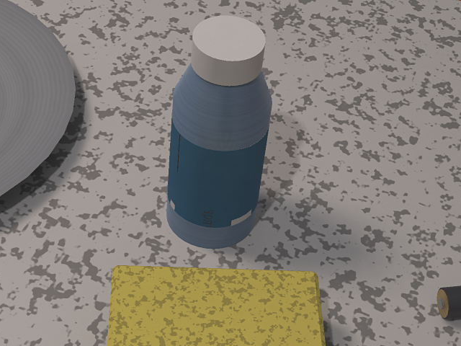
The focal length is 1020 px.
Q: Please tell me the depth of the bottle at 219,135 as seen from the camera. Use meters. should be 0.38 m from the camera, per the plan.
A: 0.426 m
